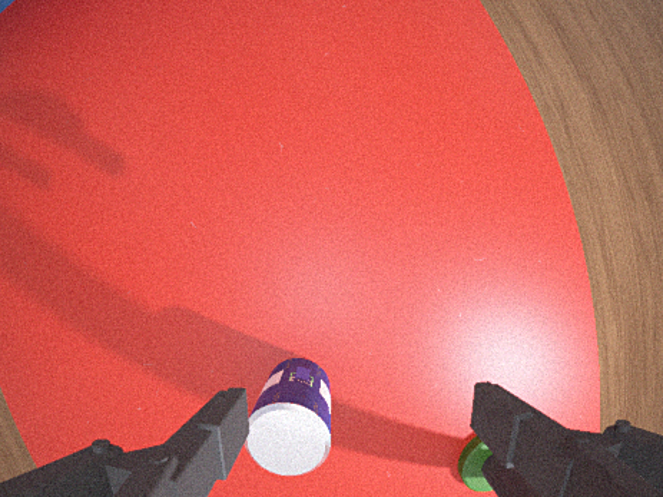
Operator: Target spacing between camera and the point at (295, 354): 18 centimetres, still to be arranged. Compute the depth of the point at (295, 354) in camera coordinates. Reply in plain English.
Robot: The z-distance from the camera to the point at (295, 354) is 34 centimetres.
